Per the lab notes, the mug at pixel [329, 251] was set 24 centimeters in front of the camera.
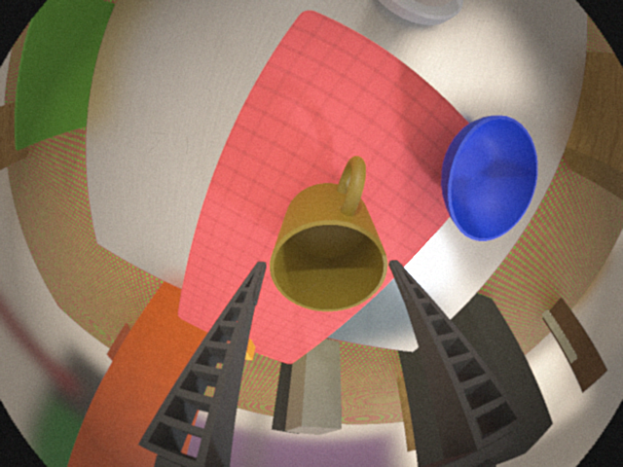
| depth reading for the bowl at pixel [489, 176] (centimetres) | 18.1 |
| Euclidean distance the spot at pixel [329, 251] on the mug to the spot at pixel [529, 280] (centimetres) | 210.5 |
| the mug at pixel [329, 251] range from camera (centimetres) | 24 |
